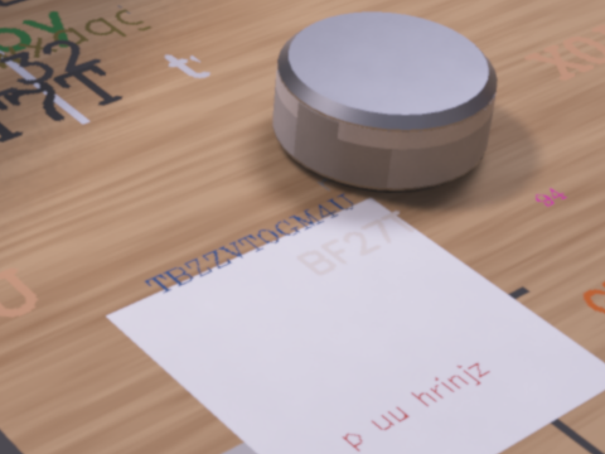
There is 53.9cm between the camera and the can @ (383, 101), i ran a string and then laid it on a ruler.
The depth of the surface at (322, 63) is 55.6cm.
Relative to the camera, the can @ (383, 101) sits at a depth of 53.9cm.
